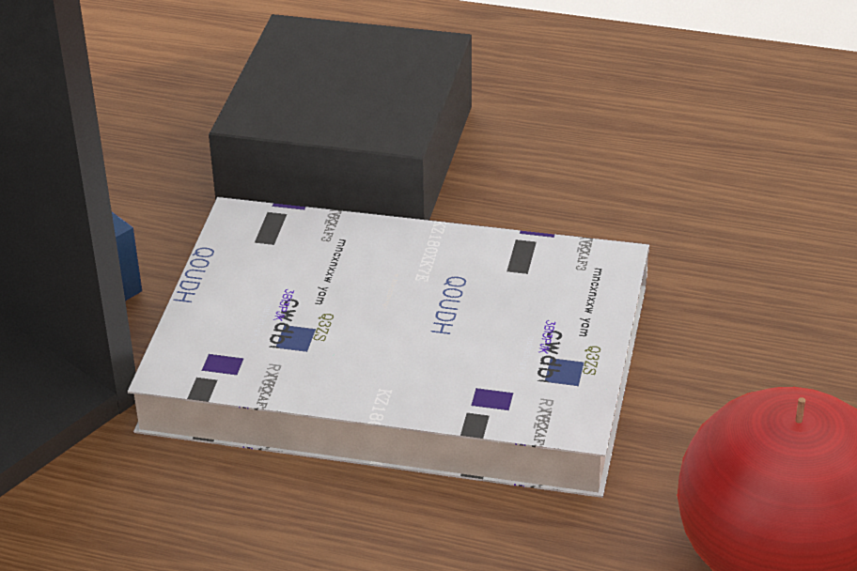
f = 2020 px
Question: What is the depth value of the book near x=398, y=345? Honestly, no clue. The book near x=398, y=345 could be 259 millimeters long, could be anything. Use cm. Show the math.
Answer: True span ≈ 19.9 cm
Edges: (167, 307), (627, 371)
Apparent span = √((627 - 167)² + (371 - 307)²) = 464 px
Depth = focal length · true span / apparent span = 2020 · 19.9 / 464 = 86.6 cm
